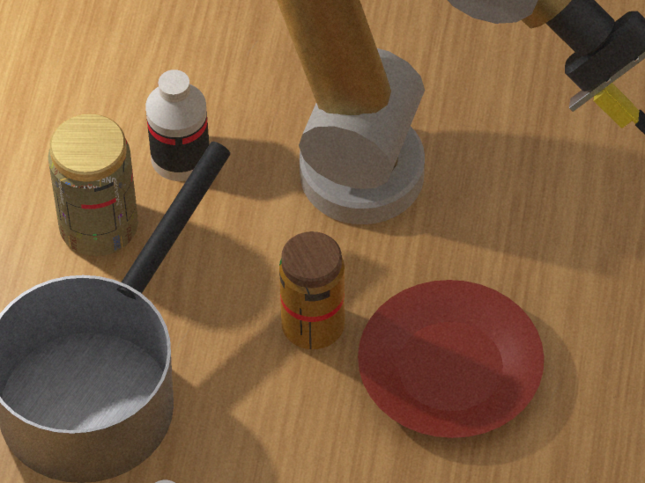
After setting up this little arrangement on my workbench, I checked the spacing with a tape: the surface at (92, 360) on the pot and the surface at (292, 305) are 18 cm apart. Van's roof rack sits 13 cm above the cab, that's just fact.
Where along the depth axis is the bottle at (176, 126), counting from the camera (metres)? 2.35
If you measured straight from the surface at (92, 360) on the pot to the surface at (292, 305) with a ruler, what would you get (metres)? 0.18
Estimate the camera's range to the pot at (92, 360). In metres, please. 2.3
